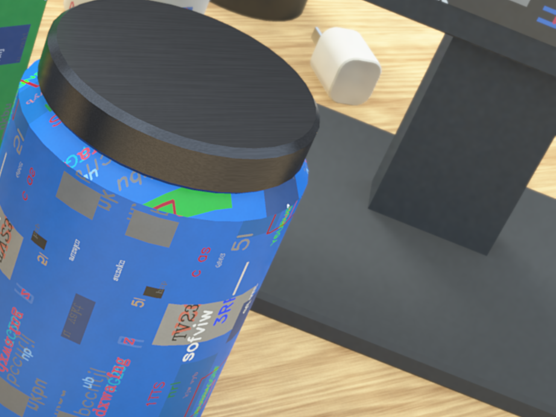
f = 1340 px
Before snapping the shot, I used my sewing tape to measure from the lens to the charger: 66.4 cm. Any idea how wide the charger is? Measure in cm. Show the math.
Distance = 66.4 cm (from the question)
Edges: (317, 78), (368, 47)
Size in pixels = sqrt((368 - 317)**2 + (78 - 47)**2) = 60 px
Actual size = distance * size in pixels / focal length = 66.4 * 60 / 1340 = 3.0 cm
